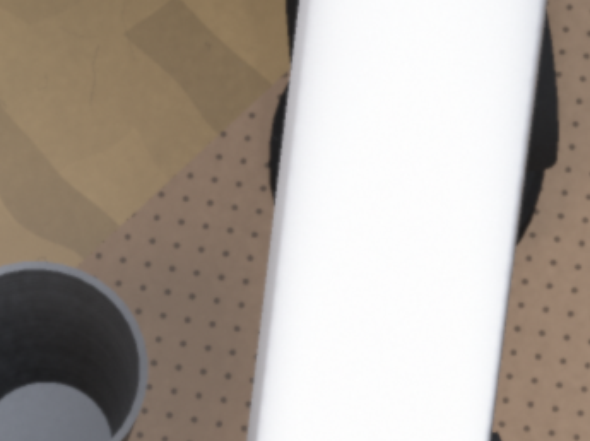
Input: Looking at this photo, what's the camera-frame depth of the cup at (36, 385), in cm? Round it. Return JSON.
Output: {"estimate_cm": 150}
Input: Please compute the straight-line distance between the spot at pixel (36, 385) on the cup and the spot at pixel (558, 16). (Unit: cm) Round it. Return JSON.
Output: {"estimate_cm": 26}
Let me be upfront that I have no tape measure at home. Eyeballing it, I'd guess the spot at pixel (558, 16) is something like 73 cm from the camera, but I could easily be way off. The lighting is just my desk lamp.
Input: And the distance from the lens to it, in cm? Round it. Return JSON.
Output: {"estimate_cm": 156}
